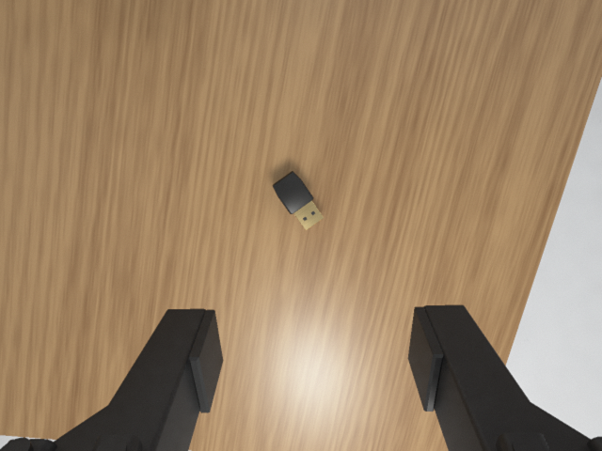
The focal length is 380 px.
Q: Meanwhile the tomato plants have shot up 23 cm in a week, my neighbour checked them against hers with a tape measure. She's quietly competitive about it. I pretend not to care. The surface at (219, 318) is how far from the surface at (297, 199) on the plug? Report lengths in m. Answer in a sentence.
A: My estimate is 0.083 meters.
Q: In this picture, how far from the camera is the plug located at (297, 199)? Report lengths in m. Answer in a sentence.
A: I'd estimate 0.201 meters.
